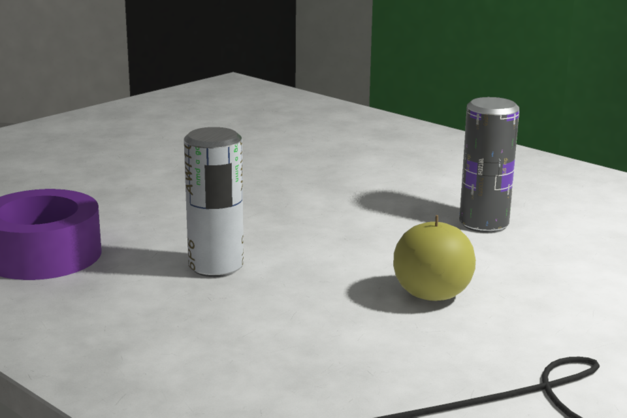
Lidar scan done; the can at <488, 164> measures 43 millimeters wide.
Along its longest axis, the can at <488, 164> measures 116 millimeters.
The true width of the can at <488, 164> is 43 millimeters.
